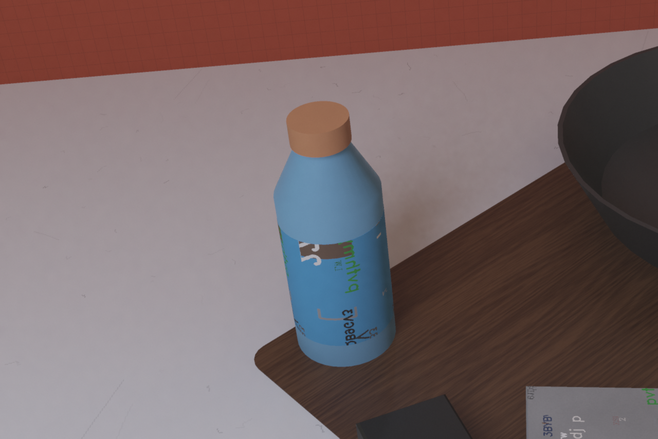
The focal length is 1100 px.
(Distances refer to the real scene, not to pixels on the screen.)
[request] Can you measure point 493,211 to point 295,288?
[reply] 6.6 inches
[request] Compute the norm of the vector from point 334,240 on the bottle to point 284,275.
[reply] 4.9 inches
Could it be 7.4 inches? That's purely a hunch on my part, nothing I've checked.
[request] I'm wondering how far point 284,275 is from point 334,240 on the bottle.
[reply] 4.9 inches
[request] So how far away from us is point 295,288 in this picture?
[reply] 22.1 inches
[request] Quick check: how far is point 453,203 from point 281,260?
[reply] 4.5 inches
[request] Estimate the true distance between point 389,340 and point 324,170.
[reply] 4.5 inches
